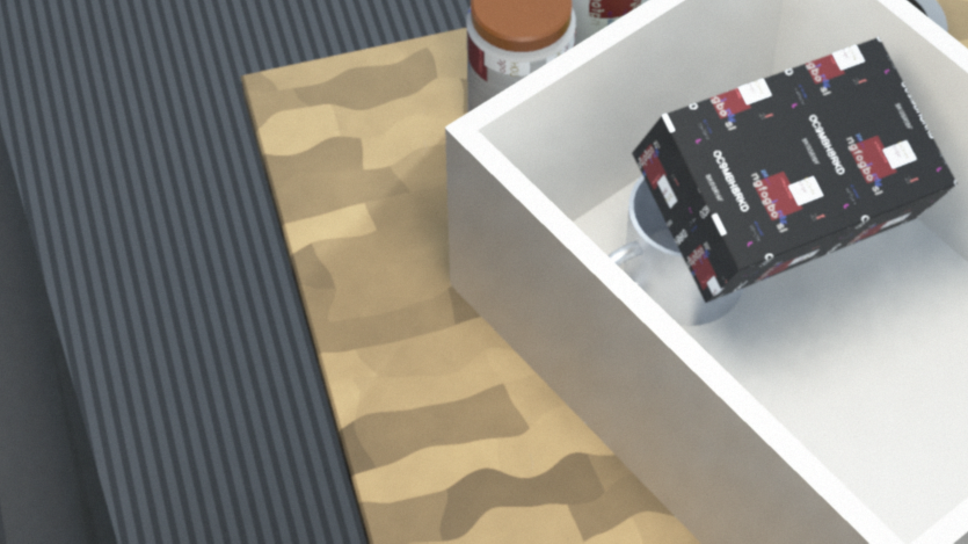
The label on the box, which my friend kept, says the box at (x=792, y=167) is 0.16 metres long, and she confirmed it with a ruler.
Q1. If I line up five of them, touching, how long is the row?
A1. 0.8 metres

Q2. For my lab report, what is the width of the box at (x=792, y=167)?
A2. 0.11 metres

